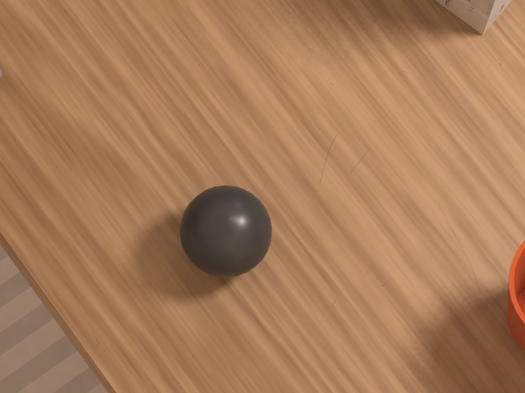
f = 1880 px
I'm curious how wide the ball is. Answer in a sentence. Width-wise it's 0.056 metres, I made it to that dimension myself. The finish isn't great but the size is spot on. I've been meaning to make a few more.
It's 0.056 metres.

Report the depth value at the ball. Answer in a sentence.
That's 1.129 metres.

